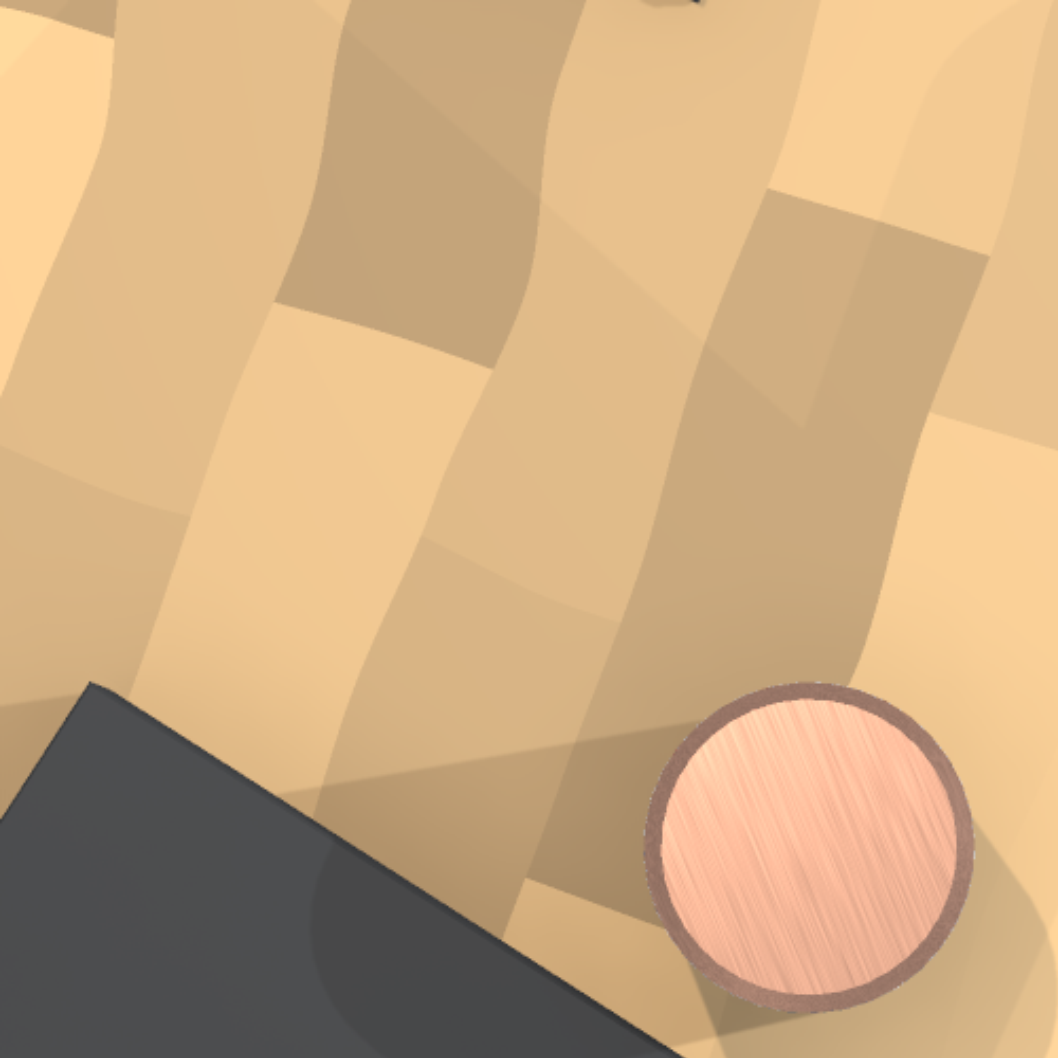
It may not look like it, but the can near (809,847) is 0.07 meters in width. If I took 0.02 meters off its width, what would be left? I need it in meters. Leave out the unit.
0.05
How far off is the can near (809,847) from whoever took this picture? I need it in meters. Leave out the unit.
1.28
